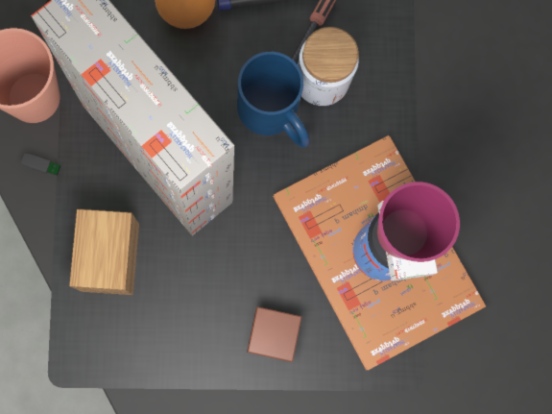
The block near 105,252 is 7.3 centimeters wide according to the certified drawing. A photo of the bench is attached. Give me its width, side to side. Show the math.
Real size ≈ 7.3 cm (from the question)
So the width is 7.3 cm.
